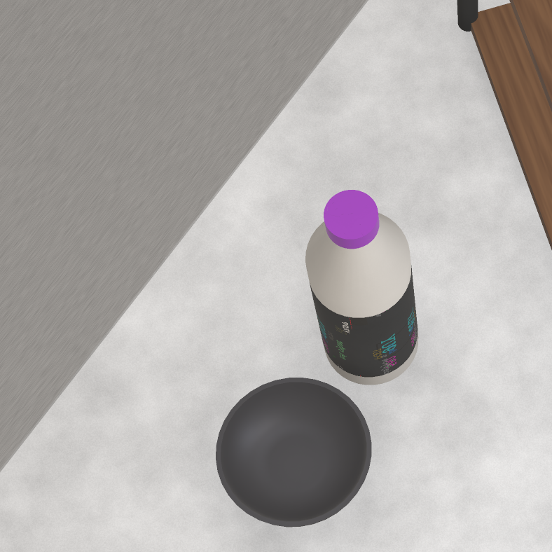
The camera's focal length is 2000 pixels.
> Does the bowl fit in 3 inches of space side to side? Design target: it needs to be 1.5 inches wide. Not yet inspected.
no
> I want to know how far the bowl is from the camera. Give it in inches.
49
